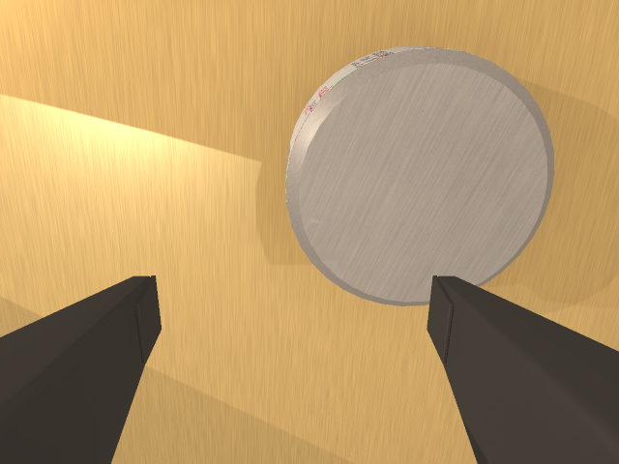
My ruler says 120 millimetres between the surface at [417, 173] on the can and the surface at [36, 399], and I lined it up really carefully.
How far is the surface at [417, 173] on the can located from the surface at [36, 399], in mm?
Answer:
120
